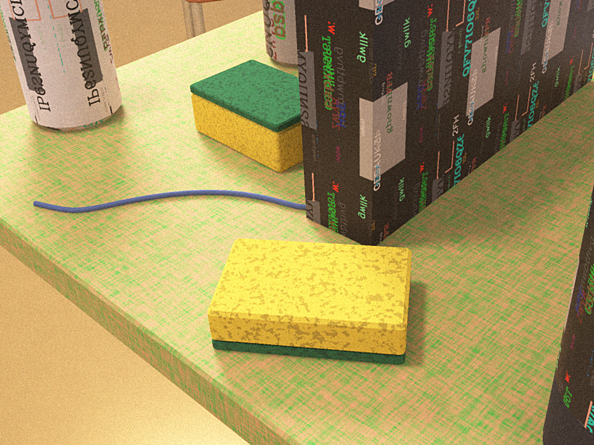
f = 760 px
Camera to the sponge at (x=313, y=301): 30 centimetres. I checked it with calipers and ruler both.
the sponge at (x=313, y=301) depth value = 30 centimetres.
